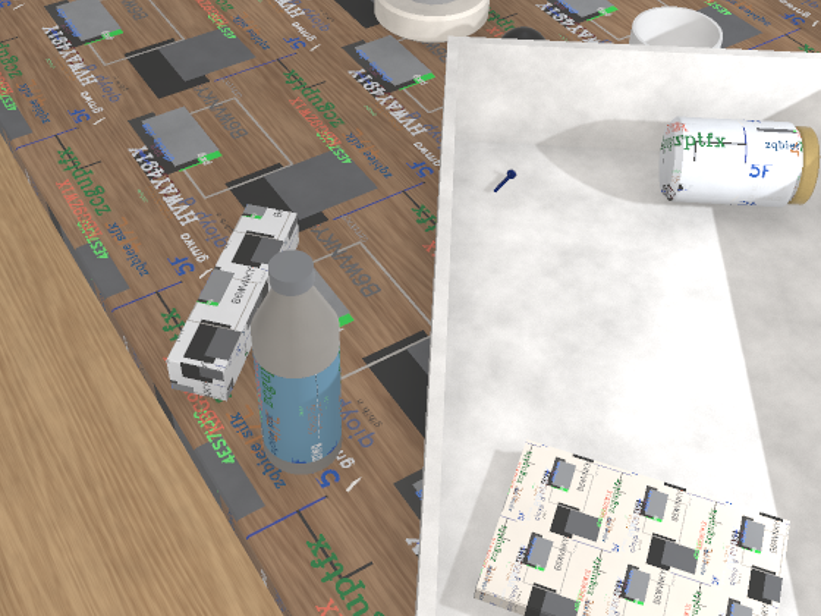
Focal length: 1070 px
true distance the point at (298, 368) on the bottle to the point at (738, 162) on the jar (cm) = 48
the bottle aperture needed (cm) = 6
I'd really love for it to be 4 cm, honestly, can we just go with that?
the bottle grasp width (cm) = 6
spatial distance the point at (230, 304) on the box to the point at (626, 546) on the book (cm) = 36
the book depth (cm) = 75
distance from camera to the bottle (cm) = 73
